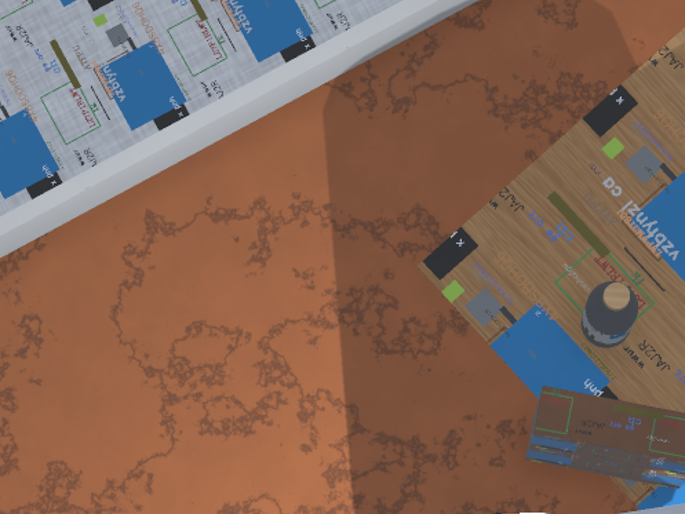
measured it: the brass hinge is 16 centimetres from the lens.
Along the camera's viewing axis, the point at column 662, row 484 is 486 centimetres out.
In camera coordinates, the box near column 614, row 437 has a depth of 460 centimetres.
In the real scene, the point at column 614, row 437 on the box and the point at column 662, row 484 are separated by 29 centimetres, point to point.
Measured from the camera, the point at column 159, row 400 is 491 centimetres away.
